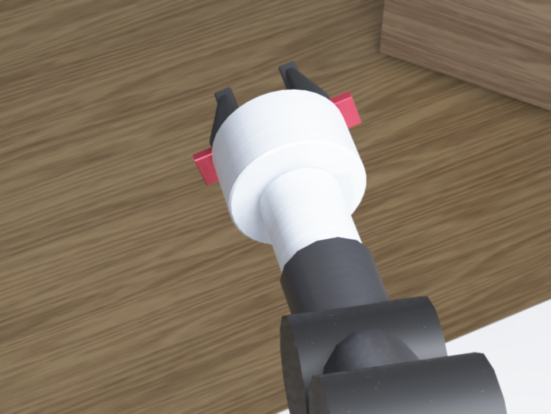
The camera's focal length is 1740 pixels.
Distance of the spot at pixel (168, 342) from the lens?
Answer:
238.1 cm
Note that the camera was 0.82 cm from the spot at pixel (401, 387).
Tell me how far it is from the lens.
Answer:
Roughly 71.7 cm. The 0.82 cm figure must have the wrong number or unit.
